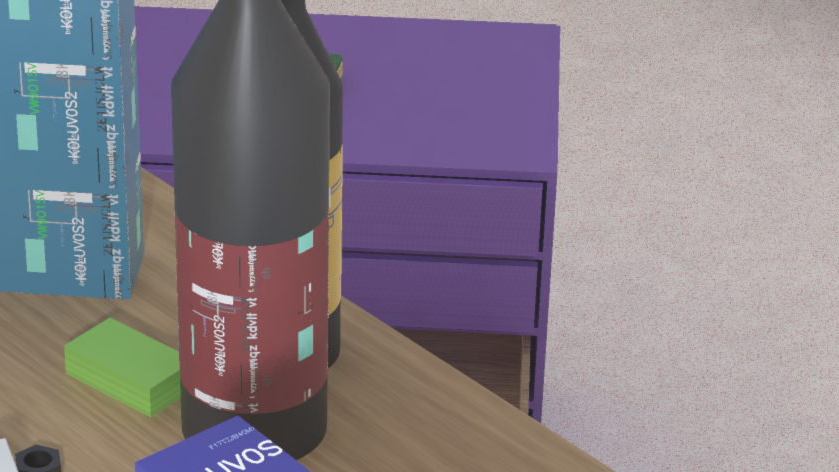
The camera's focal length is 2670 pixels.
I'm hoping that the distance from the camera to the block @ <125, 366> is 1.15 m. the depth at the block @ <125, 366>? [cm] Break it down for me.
Physical size ~ 7.5 cm
Edges: (76, 339), (179, 392)
Size in the image = sqrt((179 - 76)**2 + (392 - 339)**2) = 116 px
Depth = focal length * physical size / size in the image = 2670 * 7.5 / 116 = 172.6 cm
